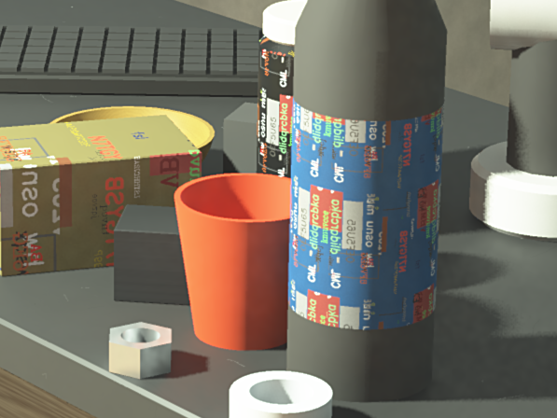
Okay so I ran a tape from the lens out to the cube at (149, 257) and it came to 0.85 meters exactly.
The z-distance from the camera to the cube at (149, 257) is 0.85 meters.
